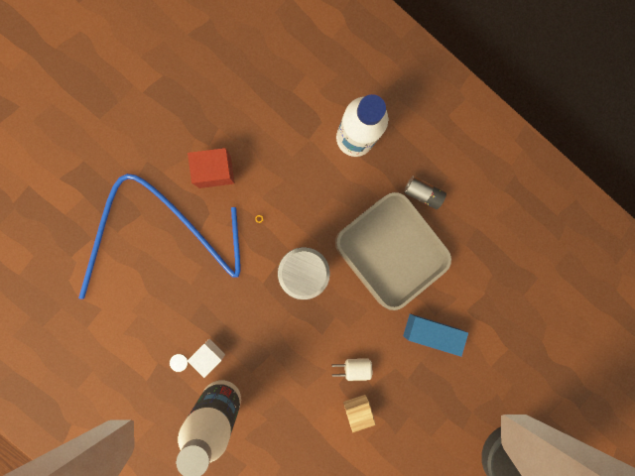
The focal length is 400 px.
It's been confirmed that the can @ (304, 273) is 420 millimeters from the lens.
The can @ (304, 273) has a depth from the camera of 420 millimeters.
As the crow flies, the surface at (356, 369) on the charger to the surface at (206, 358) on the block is 199 millimeters.
